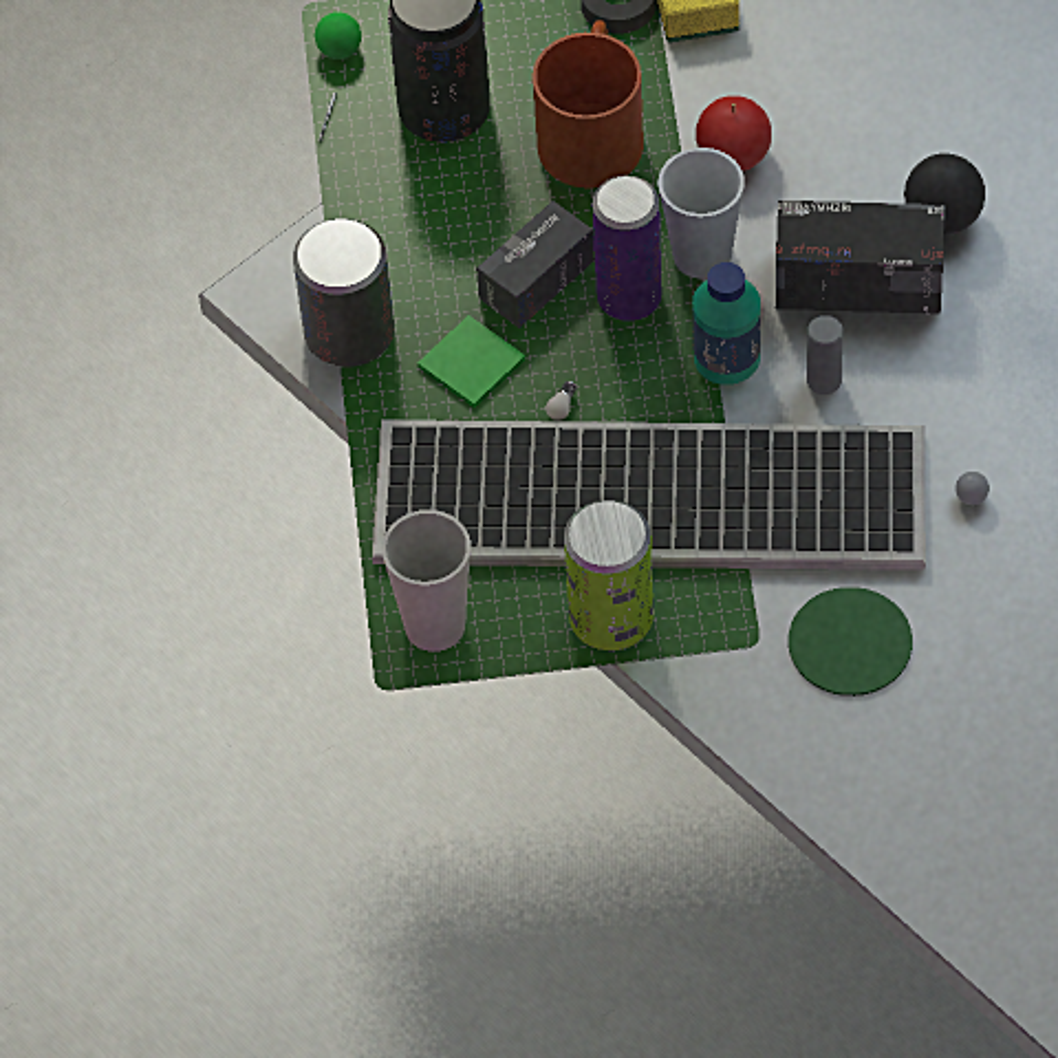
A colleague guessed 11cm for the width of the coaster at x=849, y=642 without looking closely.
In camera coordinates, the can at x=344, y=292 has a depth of 365cm.
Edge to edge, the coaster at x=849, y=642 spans 9cm.
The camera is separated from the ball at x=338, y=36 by 388cm.
